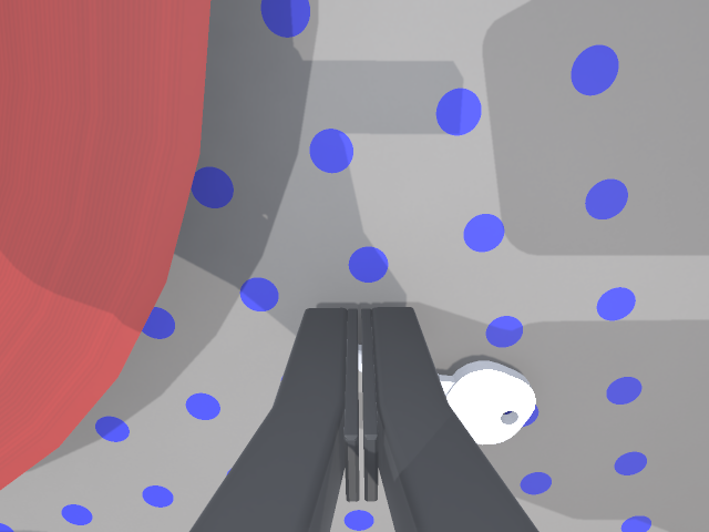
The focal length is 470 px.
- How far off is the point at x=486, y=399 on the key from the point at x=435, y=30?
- 7.5cm
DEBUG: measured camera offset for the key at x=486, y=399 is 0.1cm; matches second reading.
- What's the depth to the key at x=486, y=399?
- 0.1cm can't be right. It looks like about 10.3cm.
